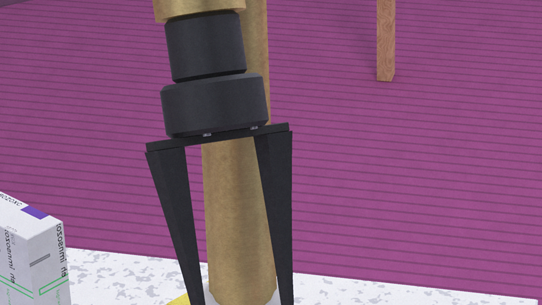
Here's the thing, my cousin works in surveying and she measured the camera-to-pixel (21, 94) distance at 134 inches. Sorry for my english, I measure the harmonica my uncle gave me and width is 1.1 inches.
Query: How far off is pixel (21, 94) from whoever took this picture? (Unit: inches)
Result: 134 inches
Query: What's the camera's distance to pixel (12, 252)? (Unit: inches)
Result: 46.3 inches
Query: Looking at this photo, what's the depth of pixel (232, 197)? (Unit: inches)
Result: 40.9 inches
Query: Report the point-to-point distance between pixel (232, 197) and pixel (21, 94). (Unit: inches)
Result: 95.4 inches
